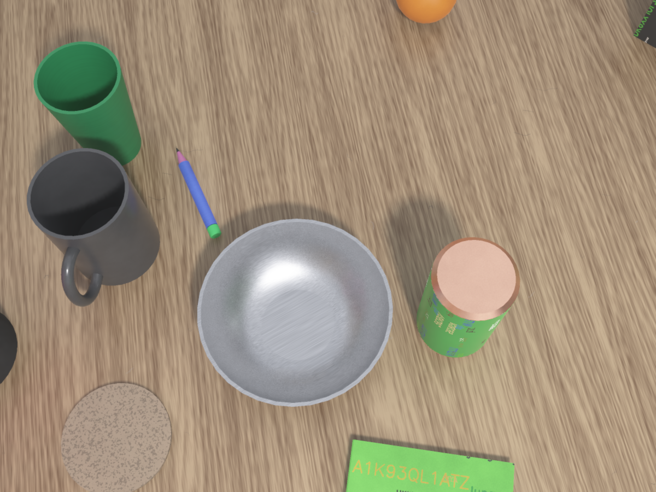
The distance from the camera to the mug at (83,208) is 26.6 in.
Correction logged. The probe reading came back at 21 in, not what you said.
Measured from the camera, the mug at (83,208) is 21 in away.
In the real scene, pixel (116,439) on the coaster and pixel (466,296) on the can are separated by 9.8 in, point to point.
